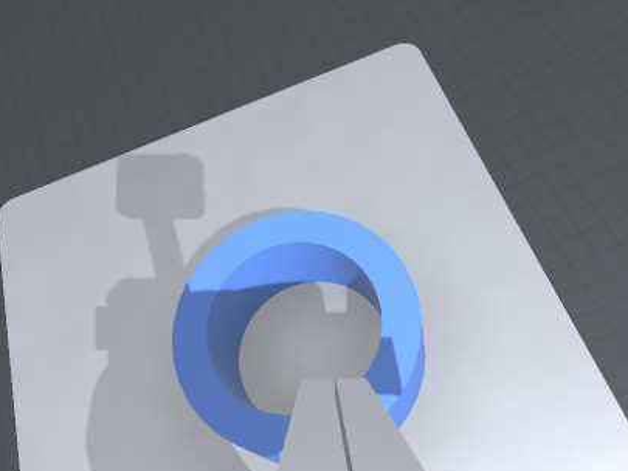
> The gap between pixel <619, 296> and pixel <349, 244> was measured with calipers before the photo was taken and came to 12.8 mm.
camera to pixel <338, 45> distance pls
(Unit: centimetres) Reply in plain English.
About 39 centimetres from the camera.
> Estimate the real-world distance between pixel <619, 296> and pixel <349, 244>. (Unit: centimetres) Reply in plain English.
It looks closer to 12.8 centimetres, so I'd double-check that 12.8 mm.
